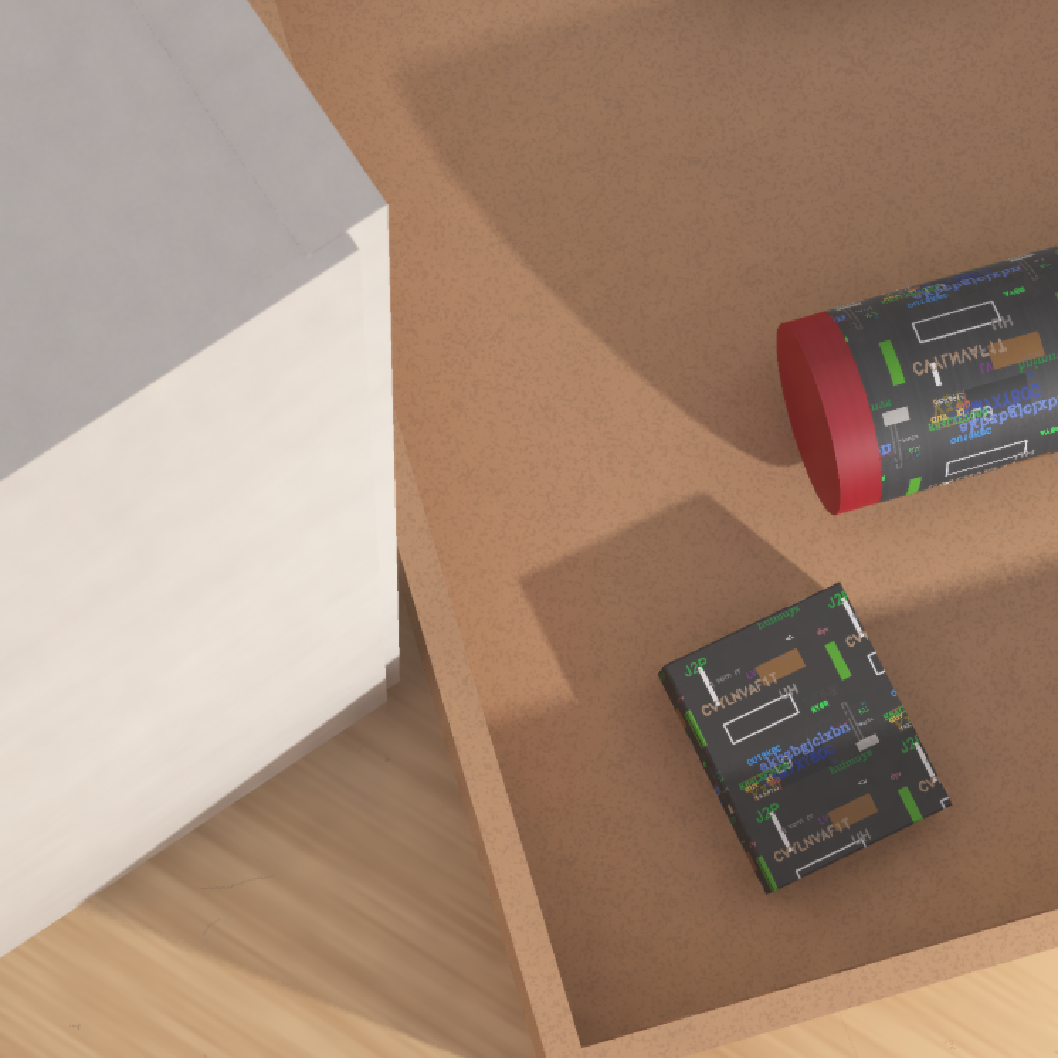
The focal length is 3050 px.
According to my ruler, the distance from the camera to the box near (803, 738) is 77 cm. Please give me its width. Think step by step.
Distance ≈ 77.0 cm (as stated)
Opposite edges: (710, 783), (895, 692)
Size in pixels = √((895 − 710)² + (783 − 692)²) = 206 px
Actual size = distance × size in pixels / focal length = 77.0 × 206 / 3050 = 5.2 cm
